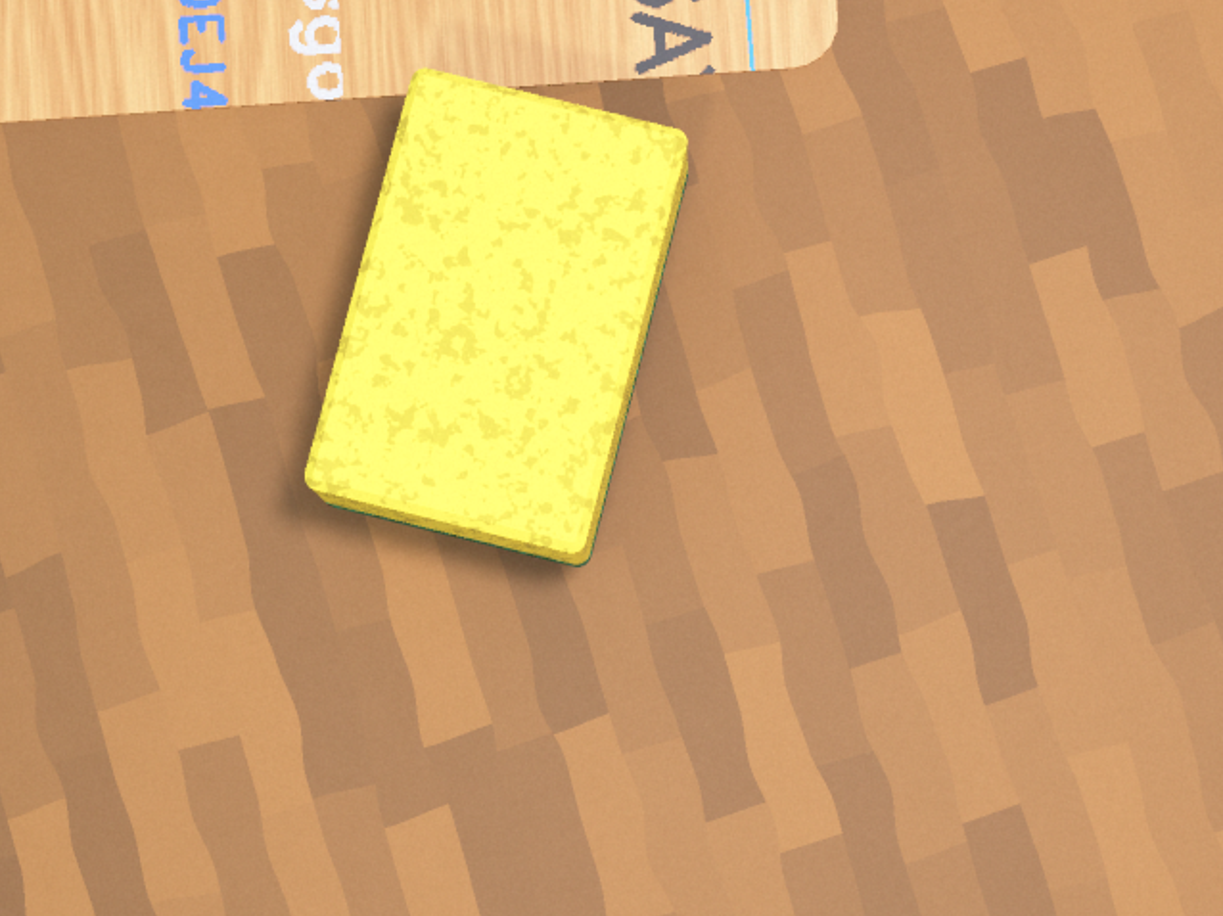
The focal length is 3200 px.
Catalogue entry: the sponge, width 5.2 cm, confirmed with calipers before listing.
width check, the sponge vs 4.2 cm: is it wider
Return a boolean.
True
